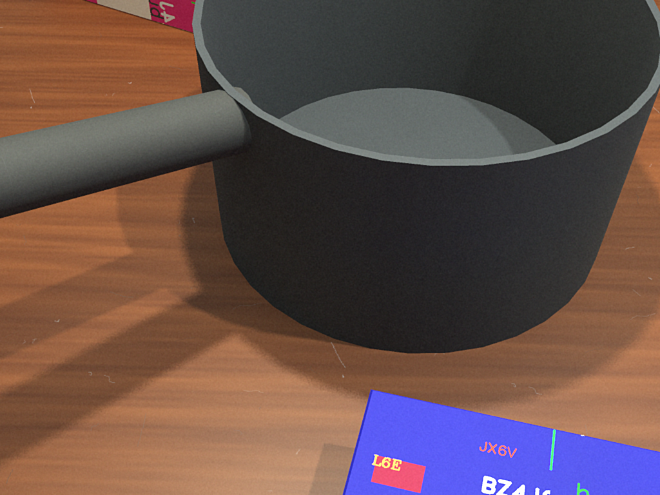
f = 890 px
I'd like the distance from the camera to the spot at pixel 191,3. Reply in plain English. The camera depth at the spot at pixel 191,3 is 46.8 centimetres.
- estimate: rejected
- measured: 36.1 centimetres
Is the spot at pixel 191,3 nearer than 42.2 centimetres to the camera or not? Yes.
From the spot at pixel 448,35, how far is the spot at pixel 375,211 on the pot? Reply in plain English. The spot at pixel 375,211 on the pot and the spot at pixel 448,35 are 13 centimetres apart.
